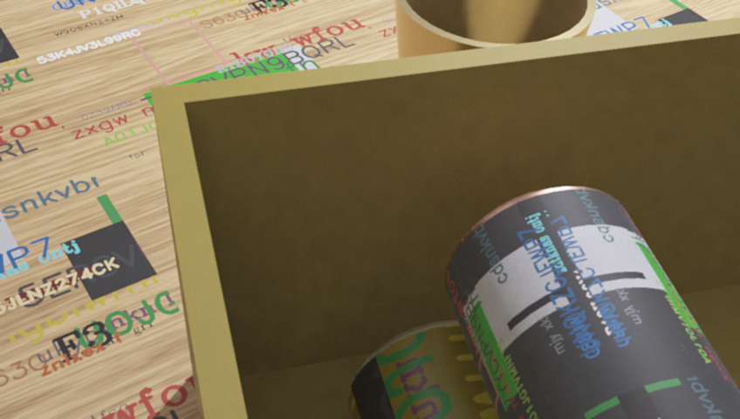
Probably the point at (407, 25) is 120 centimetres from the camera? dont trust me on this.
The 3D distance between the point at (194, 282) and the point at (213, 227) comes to 7.5 centimetres.
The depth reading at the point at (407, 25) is 32.1 centimetres.
